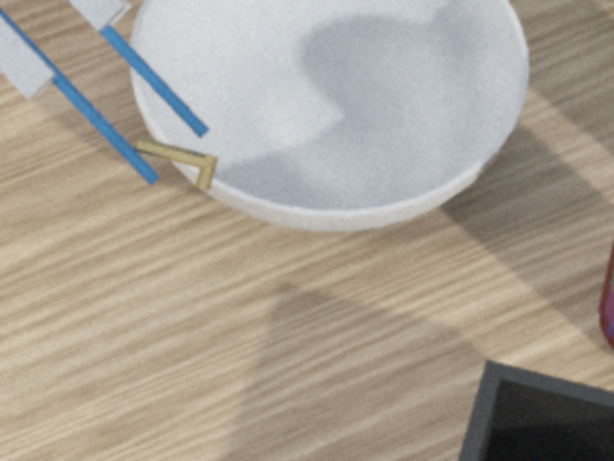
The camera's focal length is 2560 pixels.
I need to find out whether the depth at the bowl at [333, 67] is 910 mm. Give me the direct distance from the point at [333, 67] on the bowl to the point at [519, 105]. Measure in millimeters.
109

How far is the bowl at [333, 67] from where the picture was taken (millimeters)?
1214

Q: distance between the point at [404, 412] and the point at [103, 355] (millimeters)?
133

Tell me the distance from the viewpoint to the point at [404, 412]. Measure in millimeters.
1106

